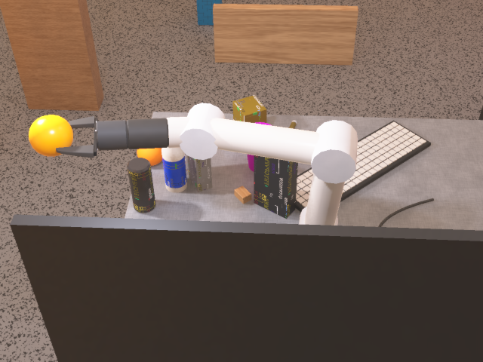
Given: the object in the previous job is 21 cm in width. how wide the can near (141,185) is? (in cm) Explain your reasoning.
Depth: about 151.1 cm
Opposite edges: (131, 186), (152, 183)
Size in pixels = sqrt((152 - 131)^2 + (186 - 183)^2) = 21 px
Focal length: about 660 px
Real size = depth * size in pixels / focal length = 151.1 * 21 / 660 = 4.8 cm
